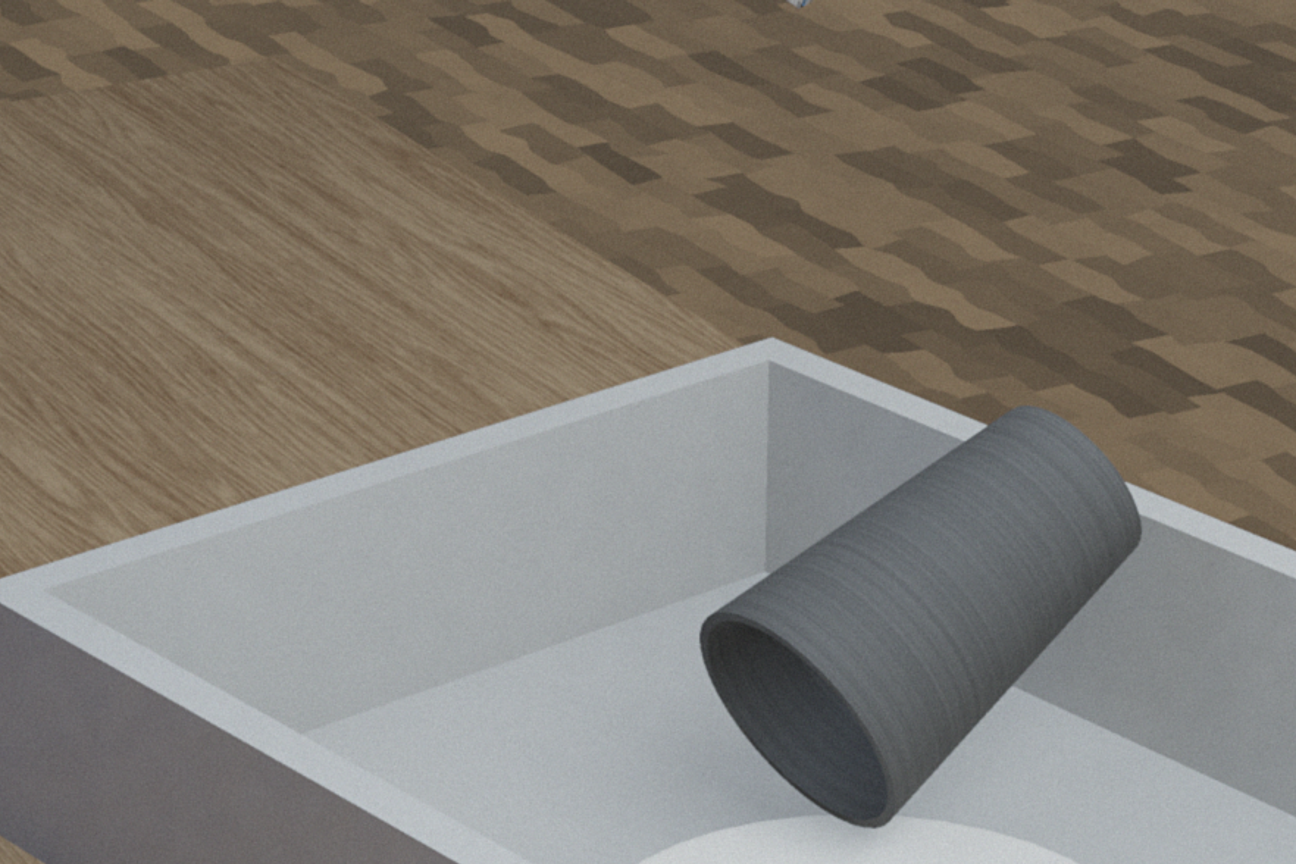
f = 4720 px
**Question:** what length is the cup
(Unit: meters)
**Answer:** Estimated 0.13 m.

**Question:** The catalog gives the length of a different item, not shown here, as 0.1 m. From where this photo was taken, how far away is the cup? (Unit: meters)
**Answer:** Around 1.26 m.

